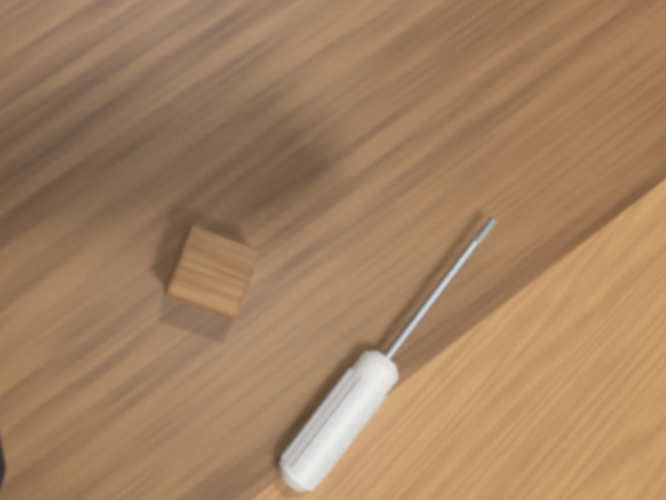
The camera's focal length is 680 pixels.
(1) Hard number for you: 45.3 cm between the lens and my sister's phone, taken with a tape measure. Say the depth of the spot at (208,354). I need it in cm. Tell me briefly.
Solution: It's about 22 cm away.
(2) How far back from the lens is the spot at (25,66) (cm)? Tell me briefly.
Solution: That's 19.5 cm.
